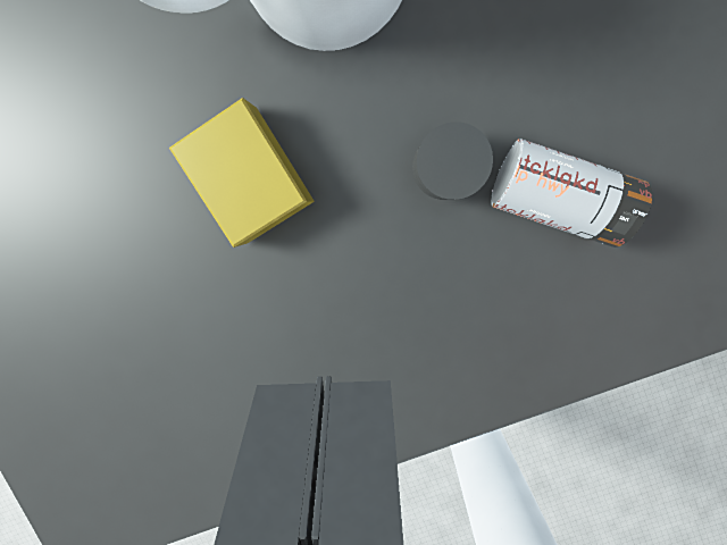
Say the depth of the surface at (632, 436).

It's about 1.085 meters away.

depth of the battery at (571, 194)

I'd say 0.193 meters.

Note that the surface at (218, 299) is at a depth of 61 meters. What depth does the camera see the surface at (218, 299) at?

It looks closer to 0.243 meters, so I'd double-check that 61 meters.

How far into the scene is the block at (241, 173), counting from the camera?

It's 0.207 meters away.

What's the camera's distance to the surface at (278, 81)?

Approximately 0.223 meters.

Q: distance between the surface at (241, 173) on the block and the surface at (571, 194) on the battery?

It comes to 0.149 meters.

